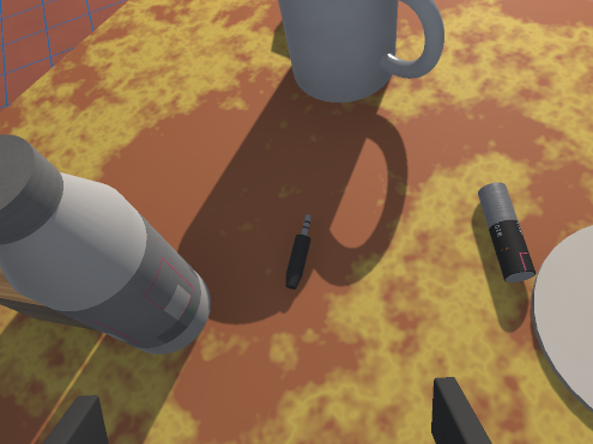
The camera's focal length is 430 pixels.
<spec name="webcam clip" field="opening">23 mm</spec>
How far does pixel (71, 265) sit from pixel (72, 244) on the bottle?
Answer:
7 mm
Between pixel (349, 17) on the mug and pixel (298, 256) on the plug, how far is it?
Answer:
128 mm
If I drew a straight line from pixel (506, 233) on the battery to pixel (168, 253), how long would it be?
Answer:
157 mm
